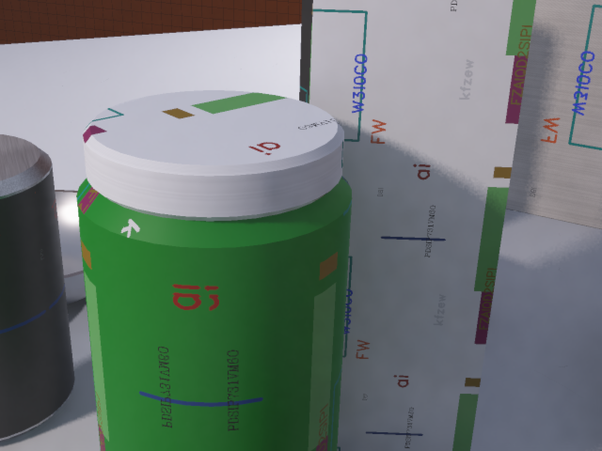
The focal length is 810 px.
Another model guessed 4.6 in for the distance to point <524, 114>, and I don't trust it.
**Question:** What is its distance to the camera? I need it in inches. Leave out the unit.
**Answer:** 20.8

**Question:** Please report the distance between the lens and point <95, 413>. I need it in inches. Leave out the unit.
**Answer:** 13.5

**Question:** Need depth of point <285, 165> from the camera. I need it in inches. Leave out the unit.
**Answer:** 8

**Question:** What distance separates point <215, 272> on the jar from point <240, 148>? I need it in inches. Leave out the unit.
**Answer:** 1.3

